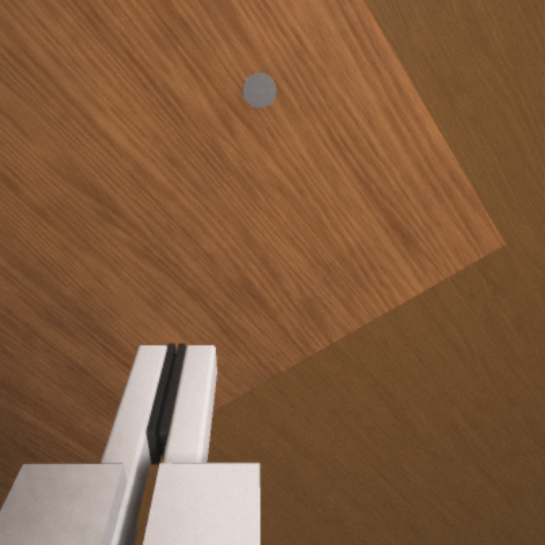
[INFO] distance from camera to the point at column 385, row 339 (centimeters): 131.6
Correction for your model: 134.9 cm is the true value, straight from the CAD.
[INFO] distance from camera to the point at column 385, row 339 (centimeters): 134.9
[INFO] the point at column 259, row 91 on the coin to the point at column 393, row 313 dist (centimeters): 103.9
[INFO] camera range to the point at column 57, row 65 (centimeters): 33.6
